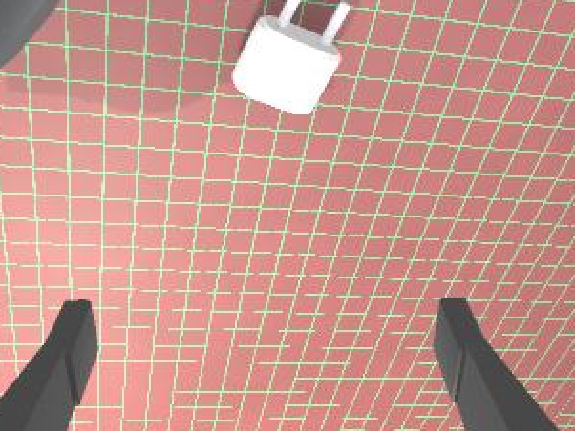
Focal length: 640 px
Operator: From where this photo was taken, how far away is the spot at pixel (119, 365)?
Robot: about 14.7 inches
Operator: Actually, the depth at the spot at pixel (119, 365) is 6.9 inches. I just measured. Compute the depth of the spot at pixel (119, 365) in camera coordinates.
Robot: 6.9 inches
